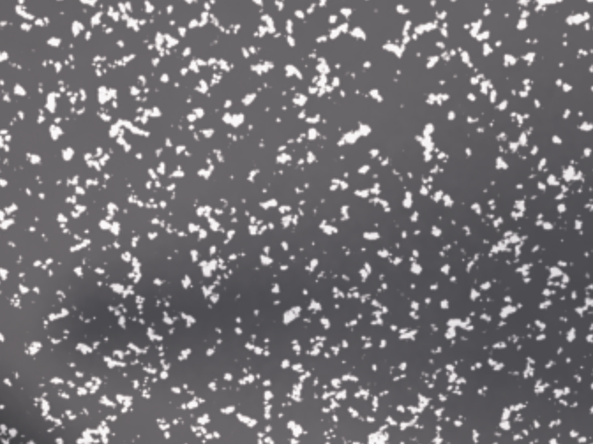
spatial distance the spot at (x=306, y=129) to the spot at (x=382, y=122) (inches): 0.6
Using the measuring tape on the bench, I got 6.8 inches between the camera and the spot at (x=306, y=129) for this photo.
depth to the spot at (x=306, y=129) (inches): 6.8
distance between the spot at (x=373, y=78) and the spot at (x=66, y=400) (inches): 3.9
